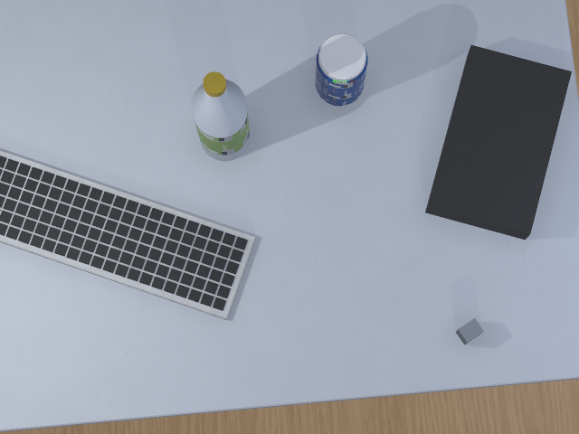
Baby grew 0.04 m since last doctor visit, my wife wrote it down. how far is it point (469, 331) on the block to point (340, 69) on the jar 0.42 m
